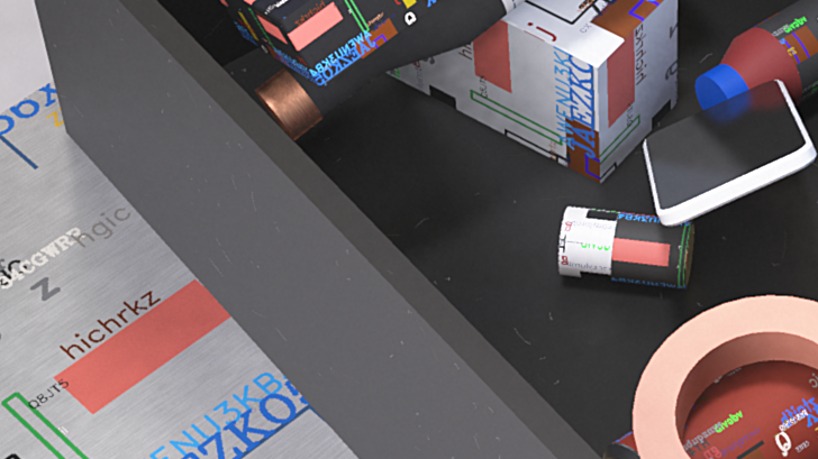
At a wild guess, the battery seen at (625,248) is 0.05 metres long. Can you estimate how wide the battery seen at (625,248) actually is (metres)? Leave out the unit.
0.03
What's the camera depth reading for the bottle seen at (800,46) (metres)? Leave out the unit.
1.34
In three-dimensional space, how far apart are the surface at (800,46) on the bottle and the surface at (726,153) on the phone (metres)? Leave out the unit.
0.13
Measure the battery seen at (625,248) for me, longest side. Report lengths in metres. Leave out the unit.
0.06
